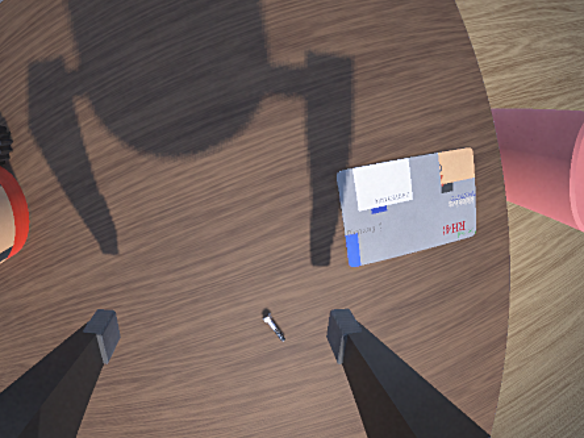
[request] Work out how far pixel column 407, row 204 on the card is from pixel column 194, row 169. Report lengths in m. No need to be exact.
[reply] Roughly 0.11 m.
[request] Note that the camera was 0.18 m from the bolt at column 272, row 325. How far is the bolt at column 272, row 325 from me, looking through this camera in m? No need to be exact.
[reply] 0.18 m.
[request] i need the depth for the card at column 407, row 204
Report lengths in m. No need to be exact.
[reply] Roughly 0.17 m.
